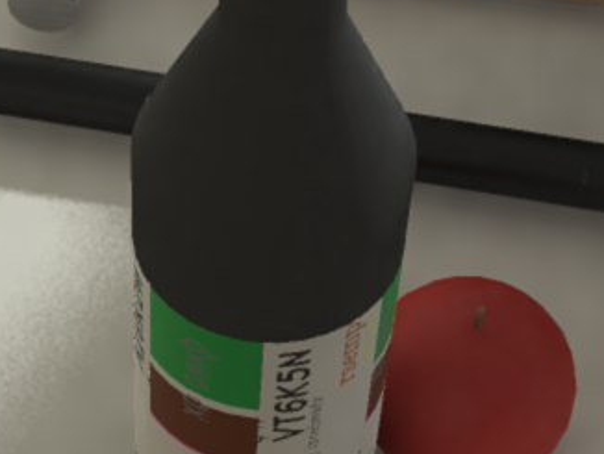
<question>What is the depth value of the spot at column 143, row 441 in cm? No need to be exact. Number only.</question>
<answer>70</answer>
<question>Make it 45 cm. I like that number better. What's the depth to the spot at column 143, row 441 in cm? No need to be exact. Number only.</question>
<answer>70</answer>
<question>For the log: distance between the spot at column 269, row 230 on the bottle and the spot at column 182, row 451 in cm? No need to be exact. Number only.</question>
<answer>12</answer>
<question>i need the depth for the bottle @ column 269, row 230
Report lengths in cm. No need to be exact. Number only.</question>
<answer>58</answer>
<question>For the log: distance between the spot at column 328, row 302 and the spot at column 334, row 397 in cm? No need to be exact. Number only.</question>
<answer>5</answer>
